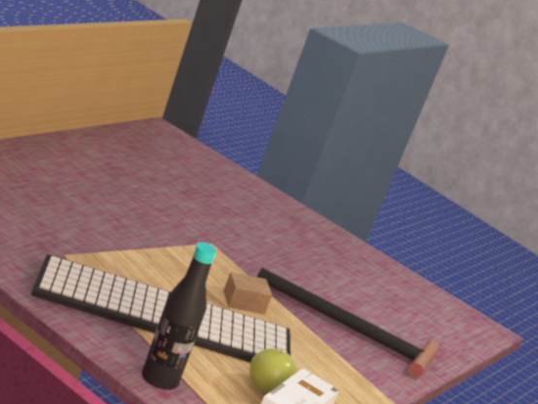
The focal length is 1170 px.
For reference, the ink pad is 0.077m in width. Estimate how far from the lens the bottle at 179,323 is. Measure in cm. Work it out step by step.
Real size ≈ 5.8 cm
Endpoints: (163, 308), (201, 322)
Size in the image = sqrt((201 - 163)^2 + (322 - 308)^2) = 40 px
Depth = focal length * real size / size in the image = 1170 * 5.8 / 40 = 169.7 cm
